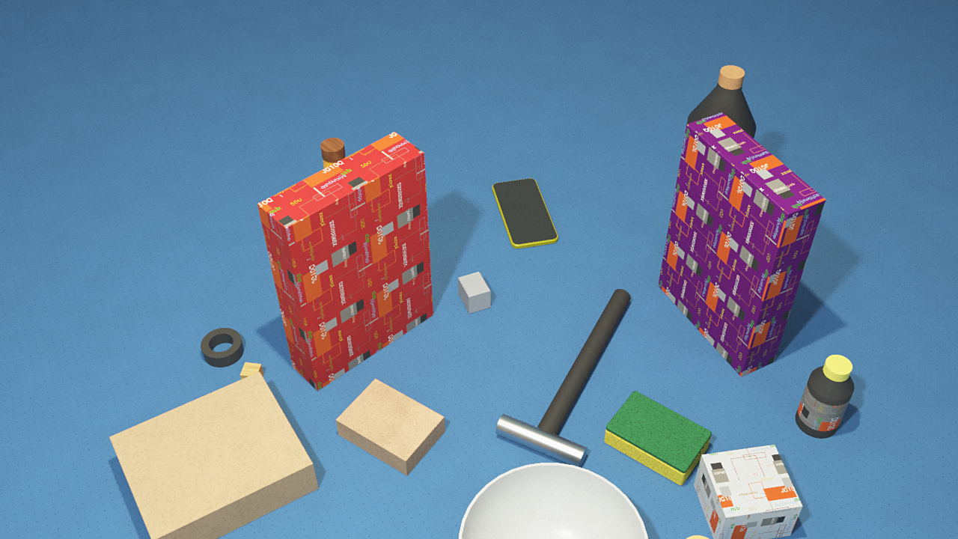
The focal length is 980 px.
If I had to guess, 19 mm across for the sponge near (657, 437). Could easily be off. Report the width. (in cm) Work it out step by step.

Depth ~ 117.1 cm
Edges: (642, 463), (672, 410)
Size in pixels = sqrt((672 - 642)**2 + (463 - 410)**2) = 61 px
True size = depth * size in pixels / focal length = 117.1 * 61 / 980 = 7.3 cm
